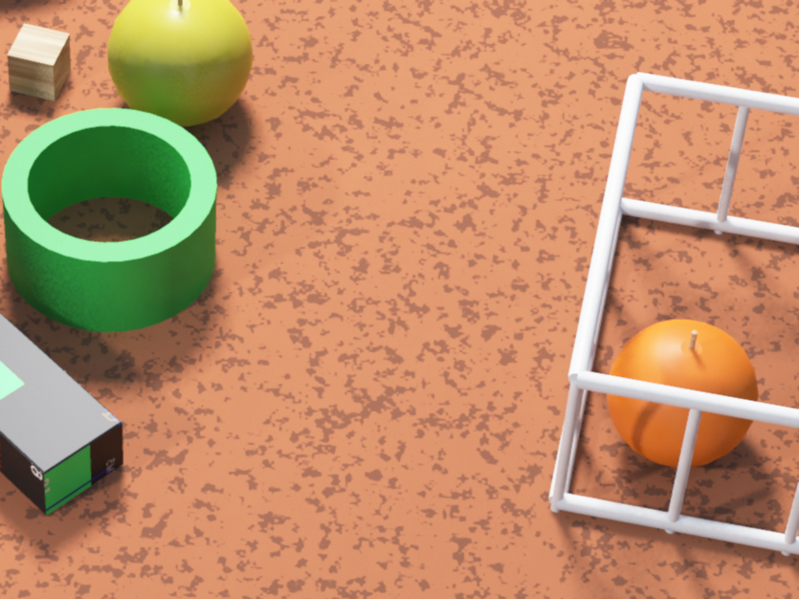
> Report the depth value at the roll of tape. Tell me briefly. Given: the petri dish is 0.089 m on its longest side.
Approximately 1.35 m.
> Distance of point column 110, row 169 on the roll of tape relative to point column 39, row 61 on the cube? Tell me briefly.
Roughly 0.08 m in a straight line.
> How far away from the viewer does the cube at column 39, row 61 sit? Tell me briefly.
1.39 m or so.
